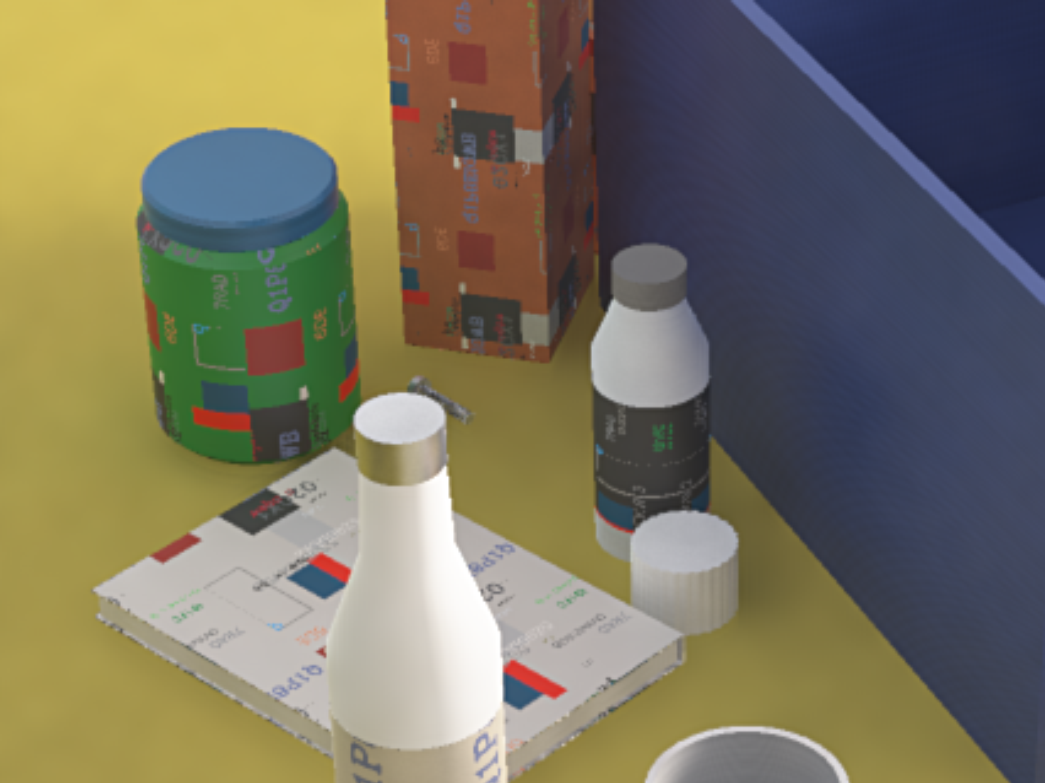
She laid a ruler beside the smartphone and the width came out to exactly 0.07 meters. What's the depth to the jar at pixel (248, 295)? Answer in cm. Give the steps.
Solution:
Actual span ≈ 8.7 cm
Edge pixels: (144, 302), (352, 288)
Span in pixels = √((352 − 144)² + (302 − 288)²) = 208 px
Focal length ≈ 3850 px
Distance = focal length × actual span ÷ span in pixels = 3850 × 8.7 ÷ 208 = 161.0 cm
